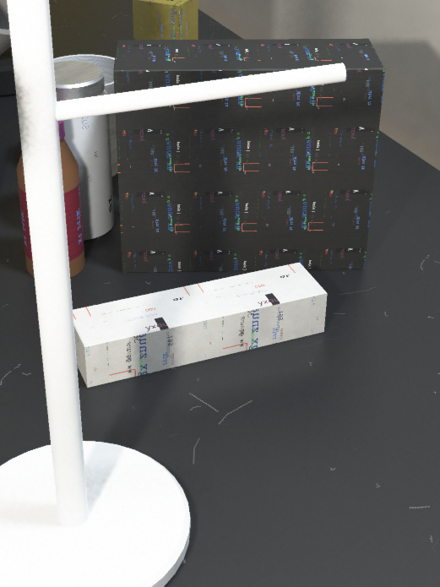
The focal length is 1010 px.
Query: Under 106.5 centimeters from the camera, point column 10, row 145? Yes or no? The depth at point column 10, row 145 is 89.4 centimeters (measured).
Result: Yes.
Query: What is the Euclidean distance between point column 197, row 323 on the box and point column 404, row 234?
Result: 22.8 centimeters.
